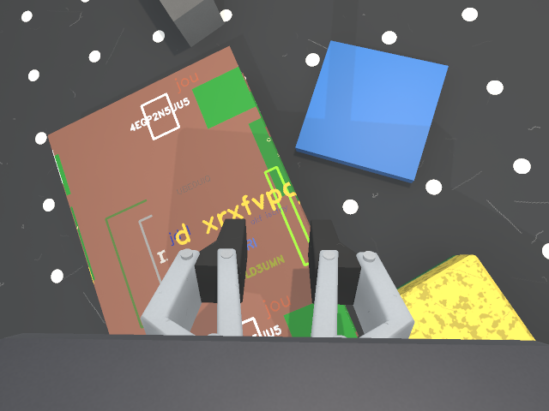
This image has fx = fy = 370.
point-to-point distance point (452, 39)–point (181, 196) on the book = 20 centimeters
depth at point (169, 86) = 23.1 centimeters
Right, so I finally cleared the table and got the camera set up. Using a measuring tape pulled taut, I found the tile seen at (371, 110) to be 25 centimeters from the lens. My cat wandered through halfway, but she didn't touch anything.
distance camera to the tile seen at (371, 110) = 25 centimeters
